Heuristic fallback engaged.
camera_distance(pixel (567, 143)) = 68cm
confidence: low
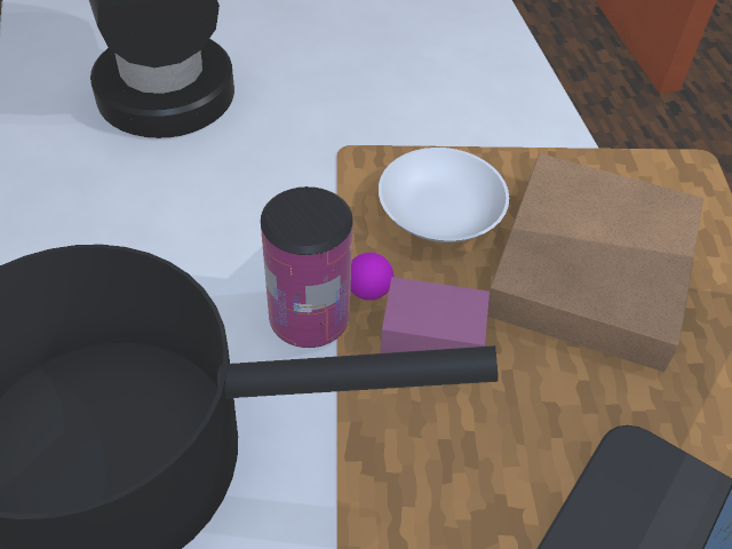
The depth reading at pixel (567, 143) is 84cm.
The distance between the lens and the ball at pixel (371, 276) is 67cm.
